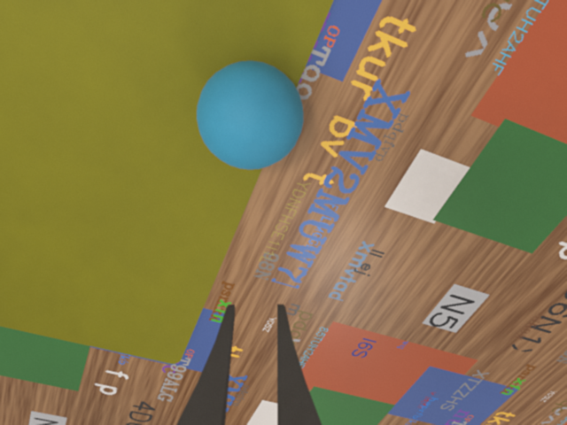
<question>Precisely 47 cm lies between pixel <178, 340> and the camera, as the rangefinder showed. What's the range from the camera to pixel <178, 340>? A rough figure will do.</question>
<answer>47 cm.</answer>
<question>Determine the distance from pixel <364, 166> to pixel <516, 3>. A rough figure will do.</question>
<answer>Approx. 14 cm.</answer>
